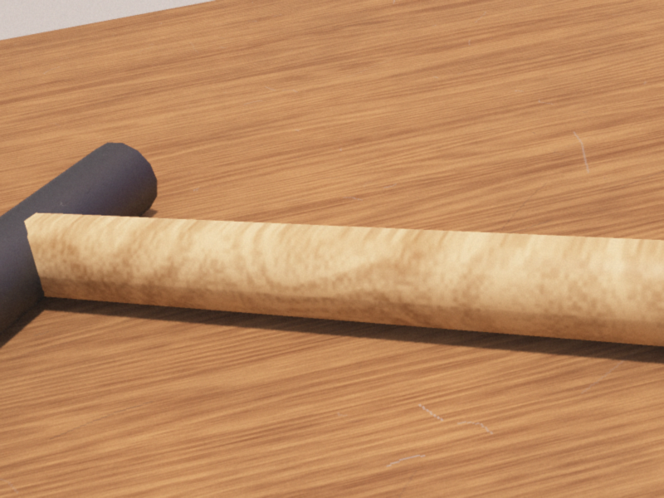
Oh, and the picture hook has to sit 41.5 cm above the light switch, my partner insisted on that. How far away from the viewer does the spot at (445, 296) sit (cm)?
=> 25.9 cm
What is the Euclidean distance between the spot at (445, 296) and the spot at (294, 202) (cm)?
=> 11.3 cm
